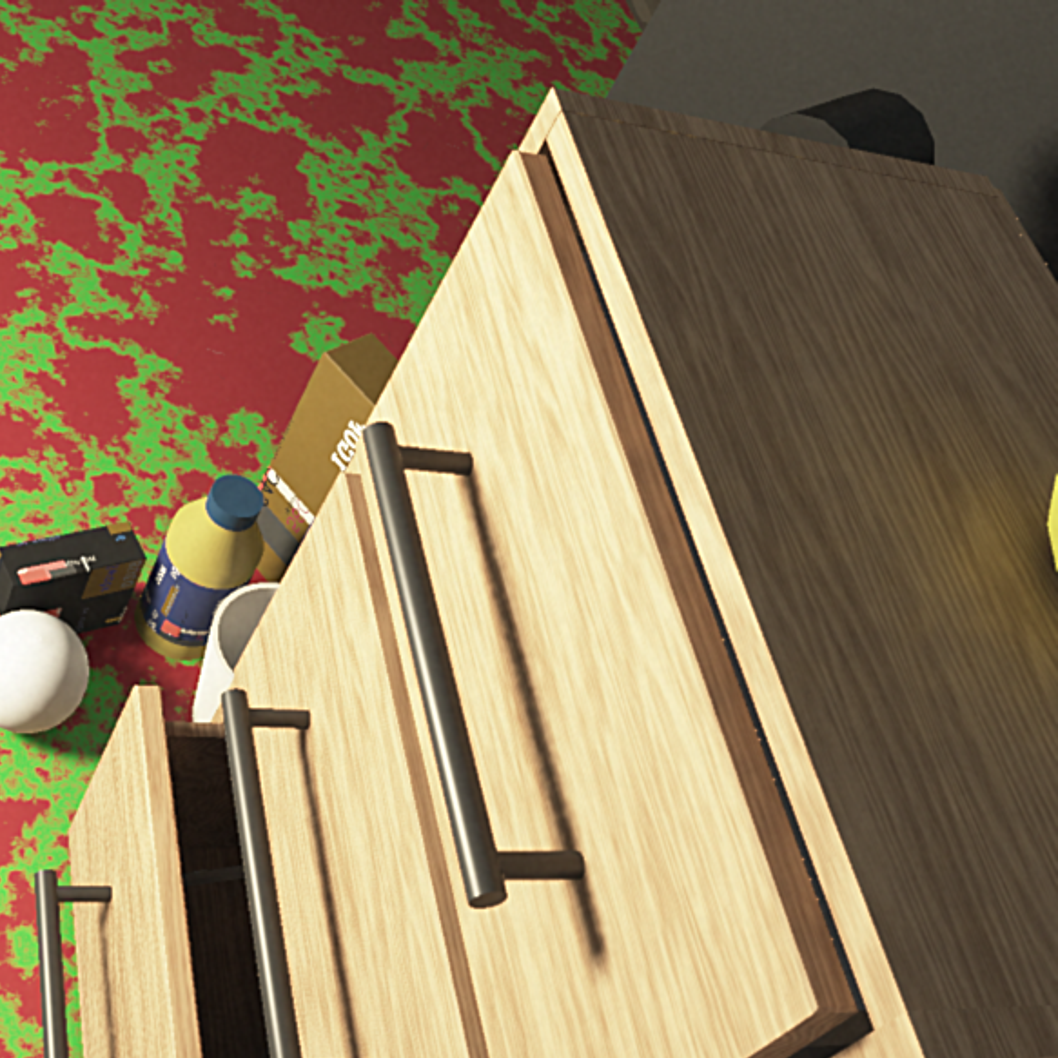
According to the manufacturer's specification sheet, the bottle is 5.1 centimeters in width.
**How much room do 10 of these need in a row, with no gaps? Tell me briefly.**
That would be 51 centimeters.

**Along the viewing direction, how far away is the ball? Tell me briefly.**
It's 81.8 centimeters away.

